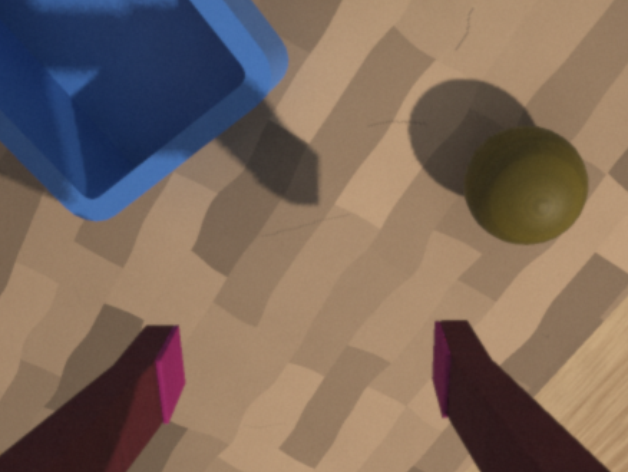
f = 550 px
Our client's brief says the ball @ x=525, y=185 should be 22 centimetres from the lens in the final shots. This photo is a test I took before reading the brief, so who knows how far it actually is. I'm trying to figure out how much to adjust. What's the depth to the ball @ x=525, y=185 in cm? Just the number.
16
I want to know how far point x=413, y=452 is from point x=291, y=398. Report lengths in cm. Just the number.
6
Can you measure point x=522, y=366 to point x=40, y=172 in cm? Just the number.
20
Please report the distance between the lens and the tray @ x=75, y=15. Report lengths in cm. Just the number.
19
